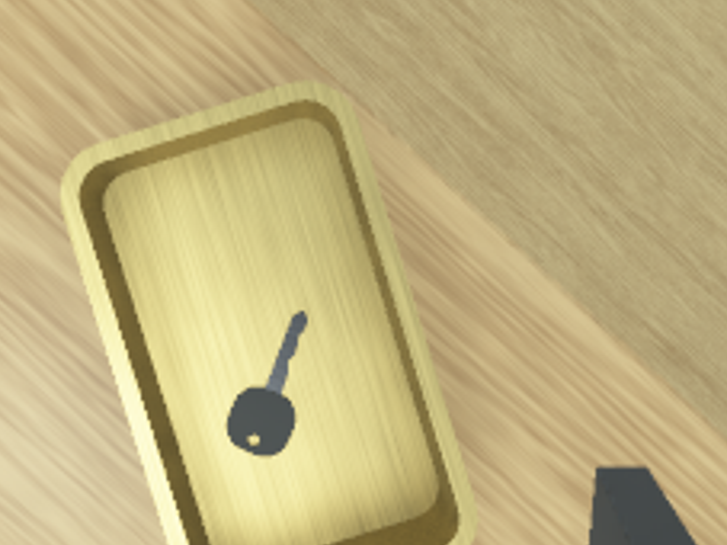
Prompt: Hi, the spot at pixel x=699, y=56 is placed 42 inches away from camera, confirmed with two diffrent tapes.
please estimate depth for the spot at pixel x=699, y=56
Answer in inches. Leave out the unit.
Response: 42

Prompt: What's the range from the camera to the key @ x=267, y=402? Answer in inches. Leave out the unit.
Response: 13.1

